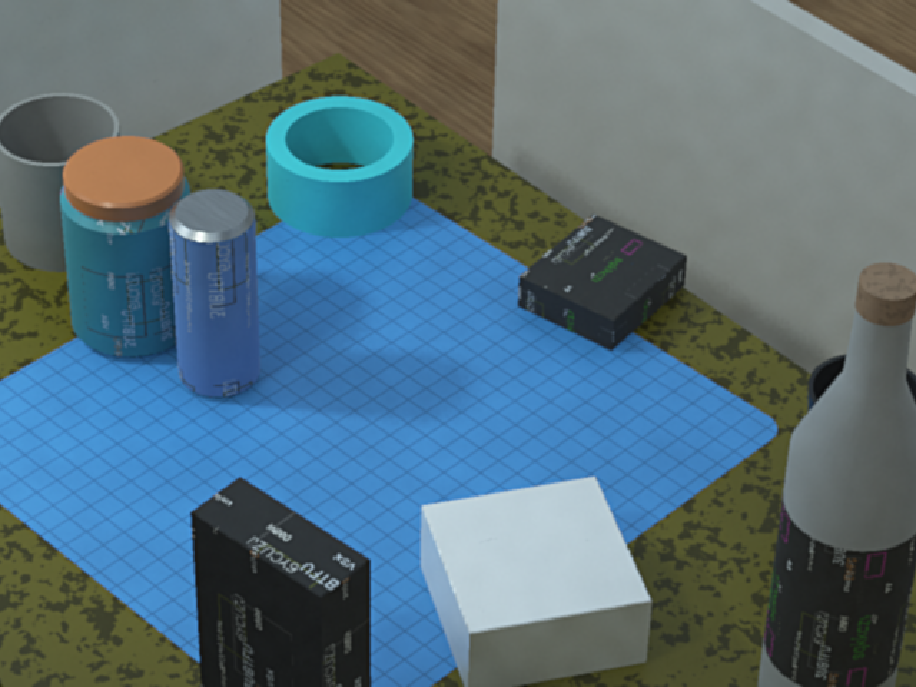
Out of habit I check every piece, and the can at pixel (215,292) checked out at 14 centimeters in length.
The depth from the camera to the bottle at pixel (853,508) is 139 centimeters.
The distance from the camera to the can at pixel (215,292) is 167 centimeters.
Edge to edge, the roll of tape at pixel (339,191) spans 10 centimeters.
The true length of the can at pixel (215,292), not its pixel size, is 14 centimeters.
